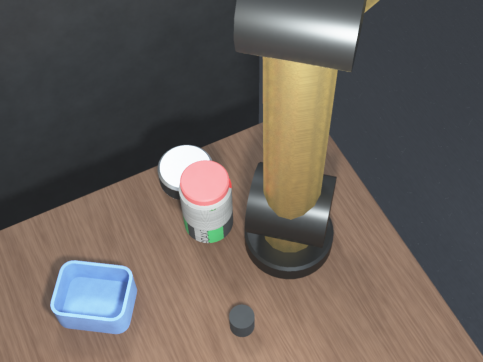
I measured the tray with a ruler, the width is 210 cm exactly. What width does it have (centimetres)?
It looks closer to 11 cm, so I'd double-check that 210 cm.
